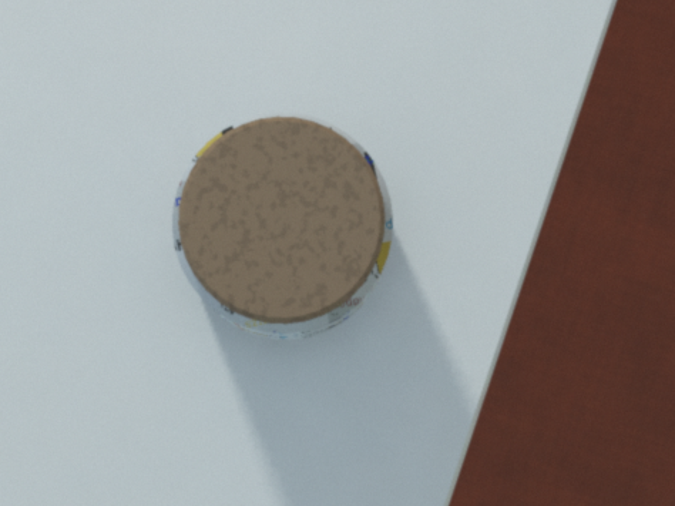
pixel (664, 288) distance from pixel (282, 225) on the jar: 39.3 in.
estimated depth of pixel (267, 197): 40.4 in.
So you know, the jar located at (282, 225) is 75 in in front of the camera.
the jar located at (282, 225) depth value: 75 in.
